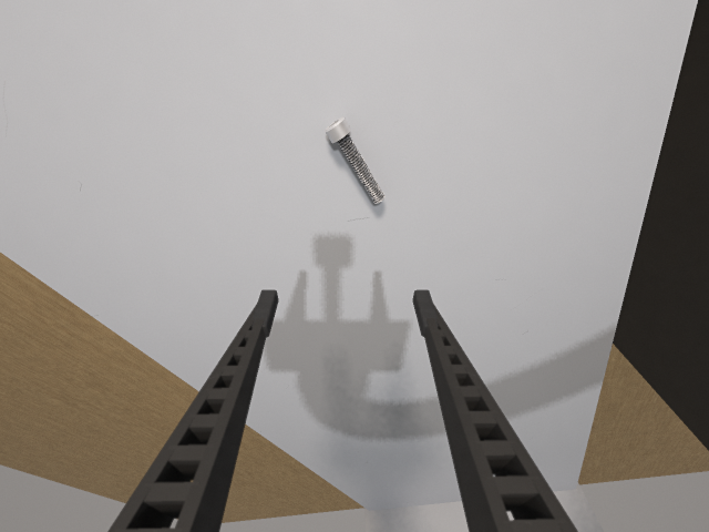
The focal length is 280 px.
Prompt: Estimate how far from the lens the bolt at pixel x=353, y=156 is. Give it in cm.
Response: 18.9 cm

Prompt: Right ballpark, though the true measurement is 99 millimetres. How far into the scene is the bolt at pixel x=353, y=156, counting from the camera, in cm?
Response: 9.9 cm

